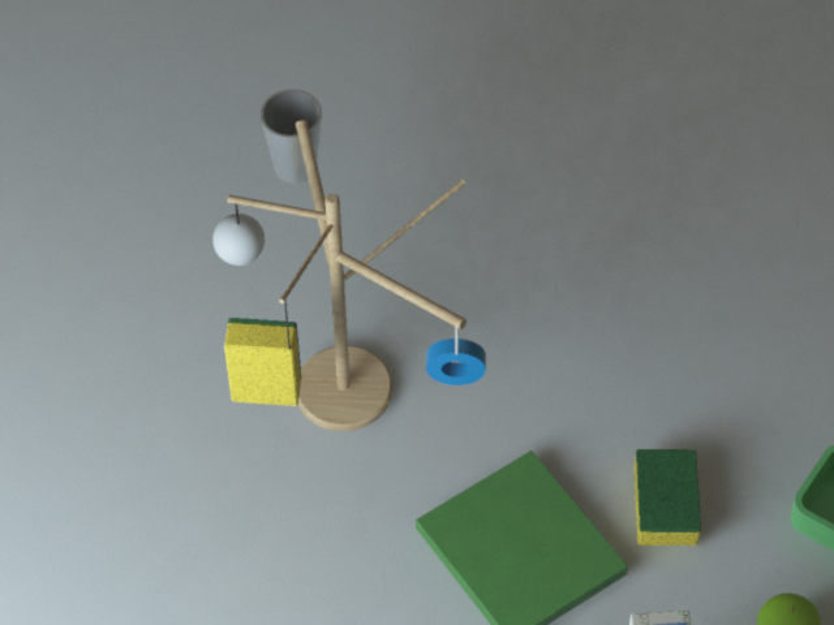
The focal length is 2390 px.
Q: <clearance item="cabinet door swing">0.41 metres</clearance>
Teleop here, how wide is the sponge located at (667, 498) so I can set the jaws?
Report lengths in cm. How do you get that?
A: Depth ≈ 272.1 cm
Edges: (636, 497), (699, 497)
Size in the image = 699 − 636 = 63 px
Actual size = depth × size in the image ÷ focal length = 272.1 × 63 ÷ 2390 = 7.2 cm
